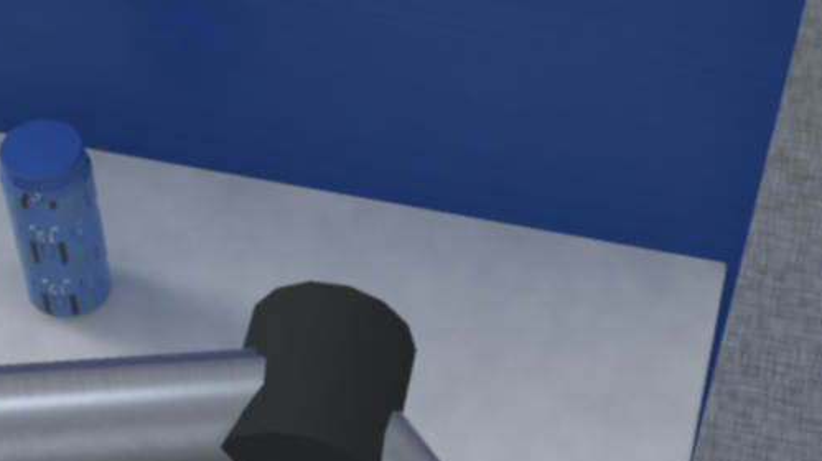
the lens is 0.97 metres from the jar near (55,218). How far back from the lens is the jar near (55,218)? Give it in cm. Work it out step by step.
Depth ≈ 97.0 cm (given)
No estimate is needed, so the answer is 97.0 cm.
